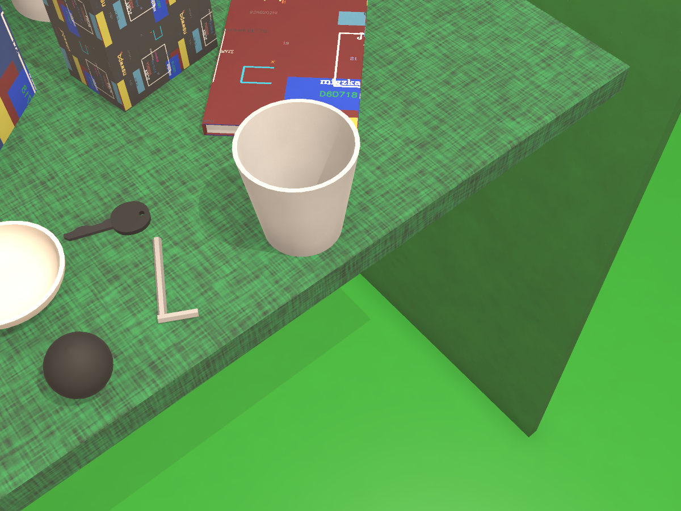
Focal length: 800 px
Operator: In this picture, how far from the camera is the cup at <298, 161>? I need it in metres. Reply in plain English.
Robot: The range from the camera to the cup at <298, 161> is 0.551m.
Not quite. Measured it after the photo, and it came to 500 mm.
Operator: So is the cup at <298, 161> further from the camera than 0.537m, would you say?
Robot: No
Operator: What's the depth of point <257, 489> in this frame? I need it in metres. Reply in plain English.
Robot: The depth of point <257, 489> is 1.23m.
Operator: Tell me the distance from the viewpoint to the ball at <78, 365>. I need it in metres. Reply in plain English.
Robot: The ball at <78, 365> has a depth from the camera of 0.415m.
